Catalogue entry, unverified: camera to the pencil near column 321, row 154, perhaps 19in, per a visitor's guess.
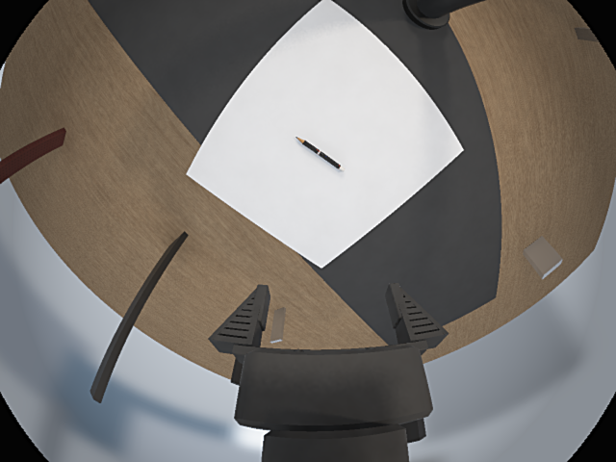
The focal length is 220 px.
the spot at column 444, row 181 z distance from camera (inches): 16
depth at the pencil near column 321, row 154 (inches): 15
